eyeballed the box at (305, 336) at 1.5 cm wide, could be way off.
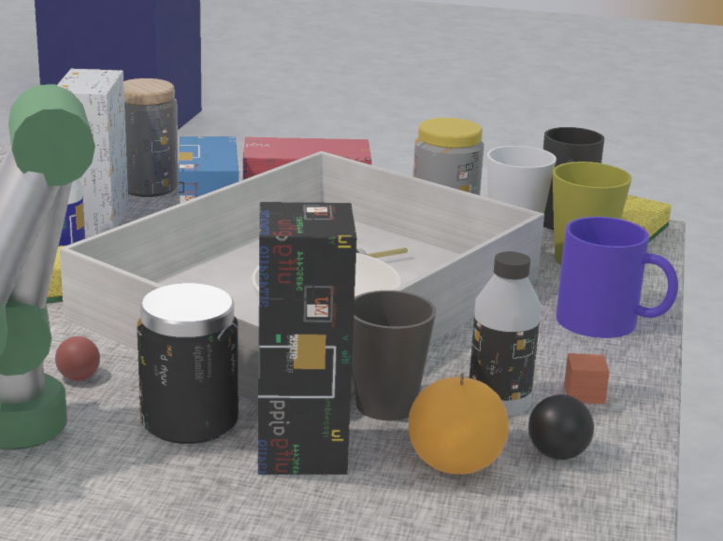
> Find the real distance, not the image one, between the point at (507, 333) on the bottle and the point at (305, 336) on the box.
approx. 20.2 cm
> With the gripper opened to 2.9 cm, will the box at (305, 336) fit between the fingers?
nope
